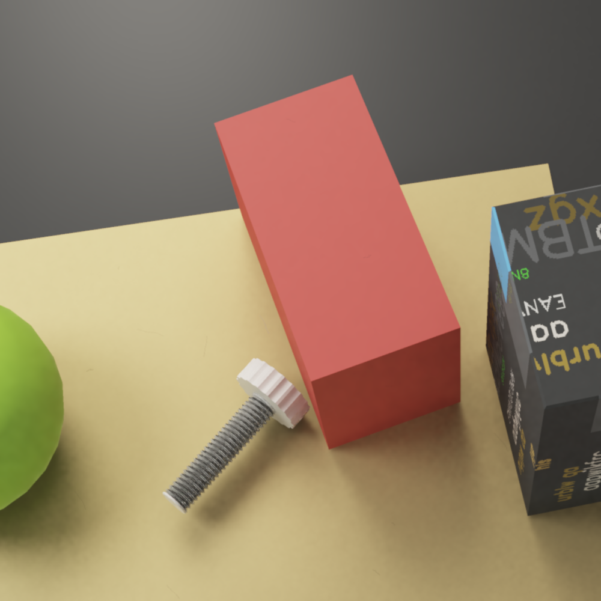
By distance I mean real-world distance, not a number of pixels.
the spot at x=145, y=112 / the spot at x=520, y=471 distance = 225 mm
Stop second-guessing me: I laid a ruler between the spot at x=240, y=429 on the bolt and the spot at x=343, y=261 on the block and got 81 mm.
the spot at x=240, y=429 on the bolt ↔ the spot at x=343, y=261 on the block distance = 81 mm
